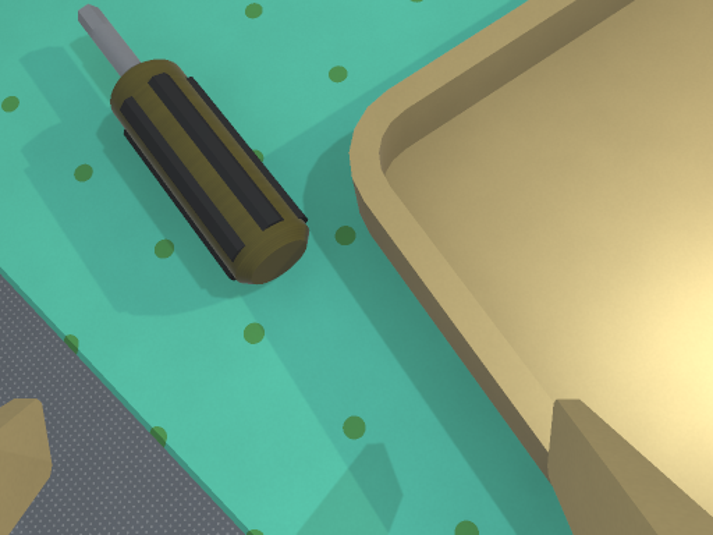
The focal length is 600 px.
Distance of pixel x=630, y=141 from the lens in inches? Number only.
6.9
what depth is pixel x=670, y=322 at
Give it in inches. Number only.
6.3
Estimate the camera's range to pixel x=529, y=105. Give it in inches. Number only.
7.1
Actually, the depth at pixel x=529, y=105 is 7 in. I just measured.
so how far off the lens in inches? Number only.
7
